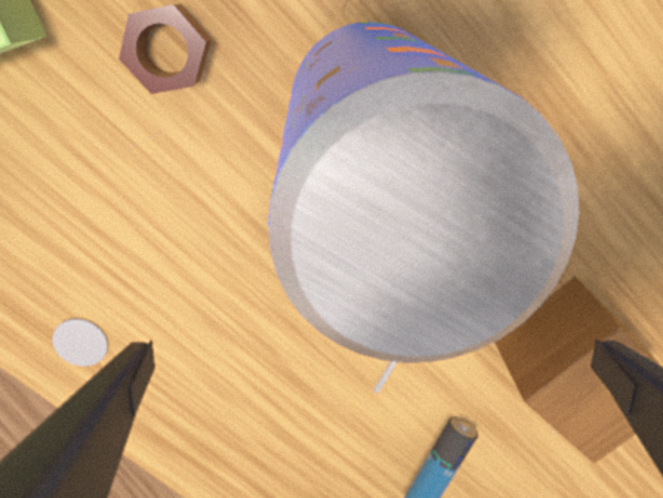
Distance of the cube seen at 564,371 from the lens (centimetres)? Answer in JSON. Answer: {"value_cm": 22.6}
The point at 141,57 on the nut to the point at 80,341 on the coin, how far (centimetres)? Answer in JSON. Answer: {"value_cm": 12.2}
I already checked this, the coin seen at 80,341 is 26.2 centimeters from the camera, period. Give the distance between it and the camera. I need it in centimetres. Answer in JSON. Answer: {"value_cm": 26.2}
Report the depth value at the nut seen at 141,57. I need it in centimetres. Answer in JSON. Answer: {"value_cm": 21.2}
